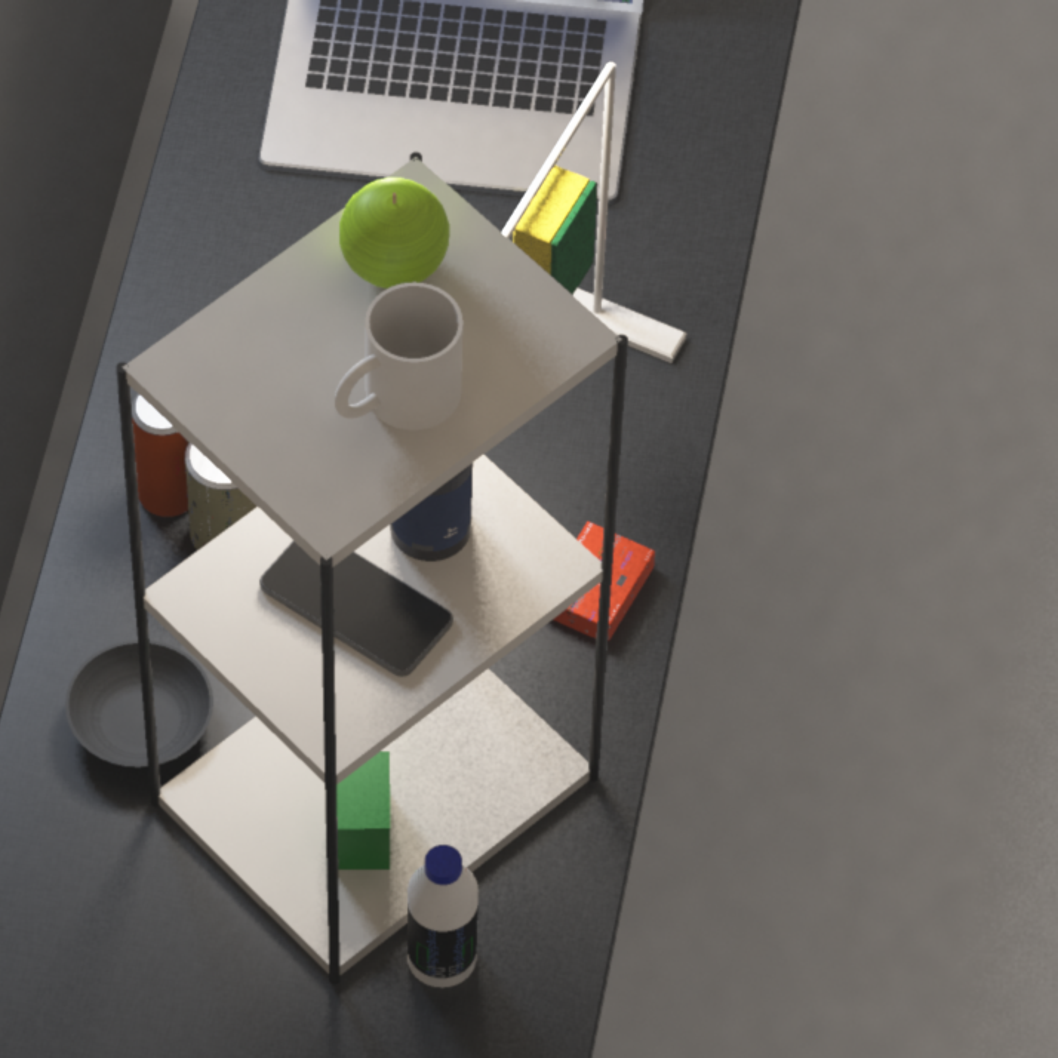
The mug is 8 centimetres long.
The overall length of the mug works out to 8 centimetres.
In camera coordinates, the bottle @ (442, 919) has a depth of 313 centimetres.
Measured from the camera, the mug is 278 centimetres away.
